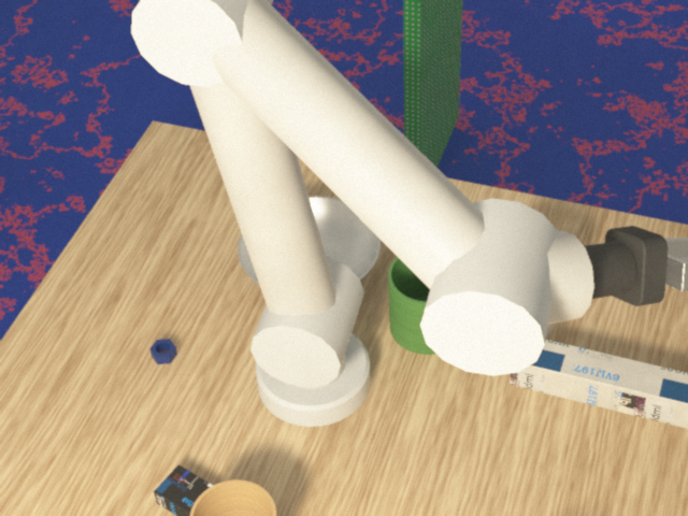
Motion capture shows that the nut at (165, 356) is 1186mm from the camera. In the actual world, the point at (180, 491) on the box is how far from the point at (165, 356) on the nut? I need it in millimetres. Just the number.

164

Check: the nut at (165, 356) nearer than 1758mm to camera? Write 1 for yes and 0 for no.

1

